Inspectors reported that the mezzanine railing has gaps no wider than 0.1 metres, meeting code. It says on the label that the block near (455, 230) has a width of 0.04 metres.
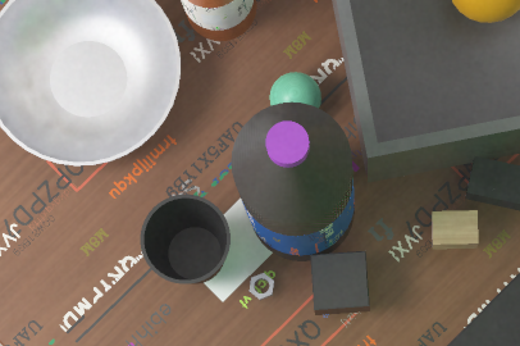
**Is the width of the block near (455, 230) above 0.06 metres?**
no

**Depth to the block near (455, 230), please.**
1.9 metres

